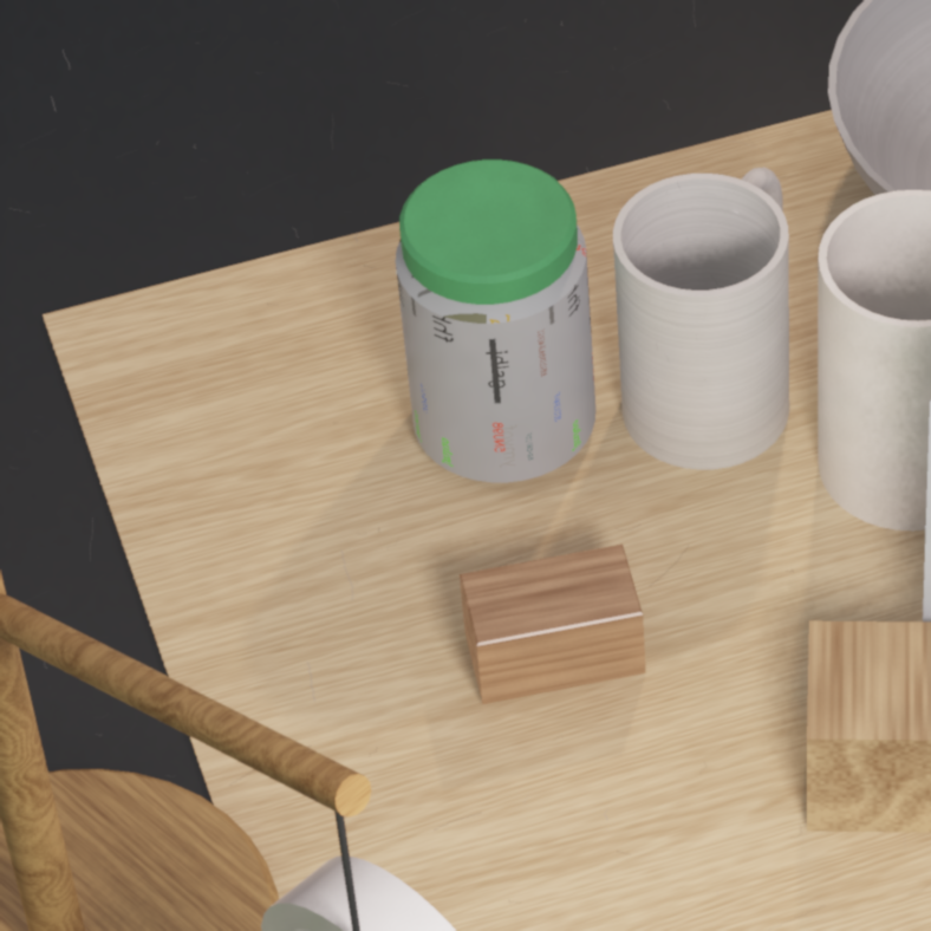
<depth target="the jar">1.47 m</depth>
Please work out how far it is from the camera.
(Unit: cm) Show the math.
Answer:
Depth = 147.0 cm (from the question)
There's nothing to calculate: the depth is 147.0 cm.
